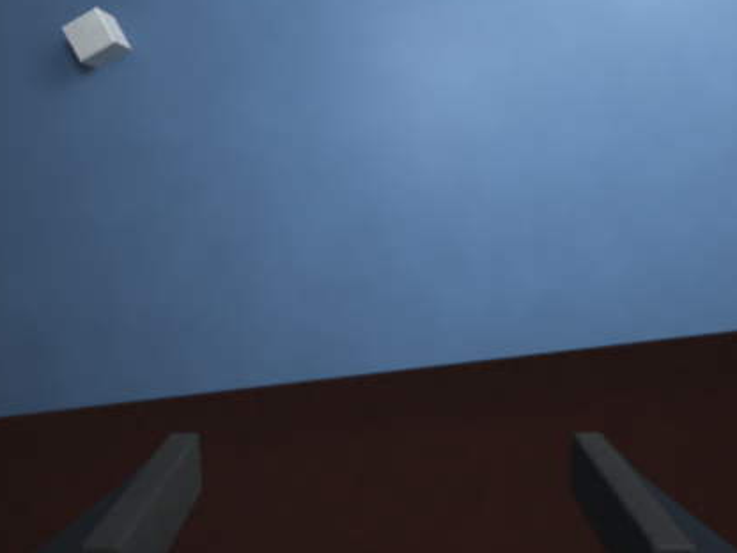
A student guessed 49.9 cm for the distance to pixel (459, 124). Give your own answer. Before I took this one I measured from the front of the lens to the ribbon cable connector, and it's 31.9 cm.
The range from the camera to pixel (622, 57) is 33.7 cm.
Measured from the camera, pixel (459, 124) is 35.1 cm away.
